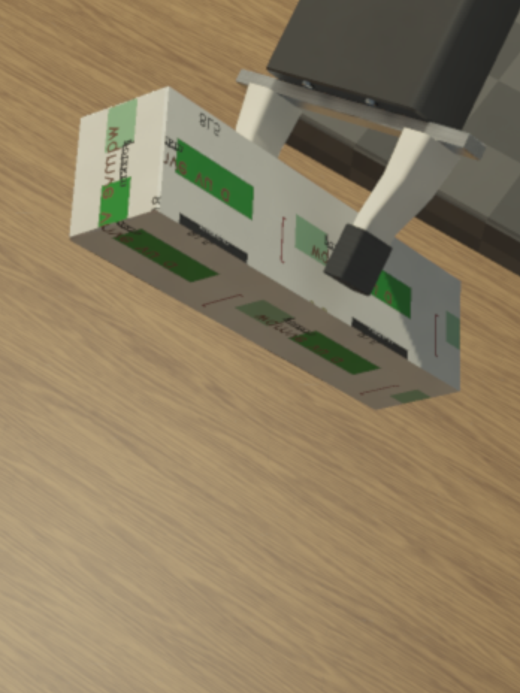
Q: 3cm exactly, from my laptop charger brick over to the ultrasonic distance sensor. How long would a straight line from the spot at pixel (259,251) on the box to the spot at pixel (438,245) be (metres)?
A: about 1.156 metres
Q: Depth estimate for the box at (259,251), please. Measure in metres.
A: about 0.7 metres
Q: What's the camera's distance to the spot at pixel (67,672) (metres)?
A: about 1.627 metres
